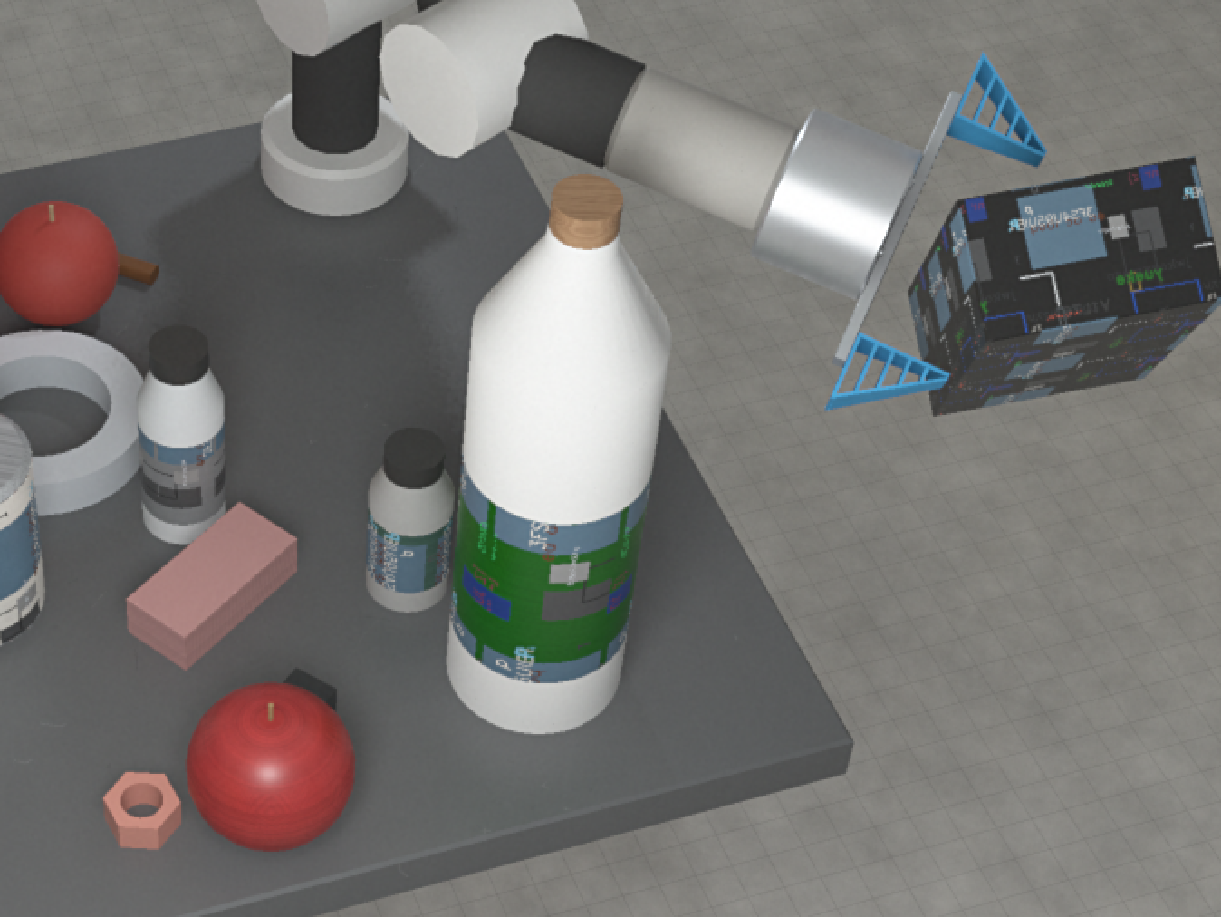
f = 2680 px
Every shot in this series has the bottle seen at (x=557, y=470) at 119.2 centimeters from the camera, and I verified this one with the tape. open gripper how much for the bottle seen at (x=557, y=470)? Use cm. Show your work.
Depth = 119.2 cm (your figure)
Endpoints: (465, 442), (650, 465)
Apparent size = sqrt((650 - 465)**2 + (465 - 442)**2) = 186 px
Actual size = depth * apparent size / focal length = 119.2 * 186 / 2680 = 8.3 cm
